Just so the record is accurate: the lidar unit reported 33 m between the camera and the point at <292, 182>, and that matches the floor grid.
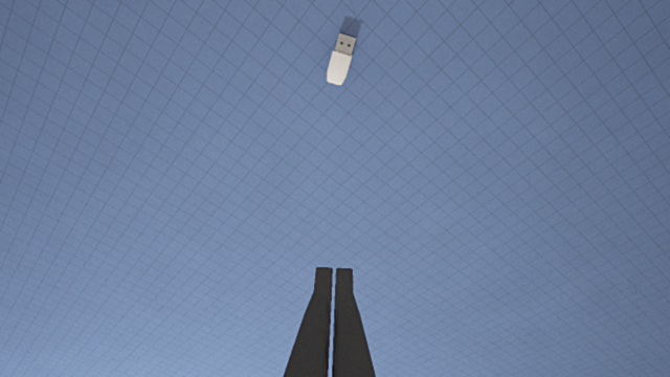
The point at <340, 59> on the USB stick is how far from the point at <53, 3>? ~19.8 cm
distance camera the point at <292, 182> Roughly 32.6 cm. The 33 m figure must have the wrong number or unit.
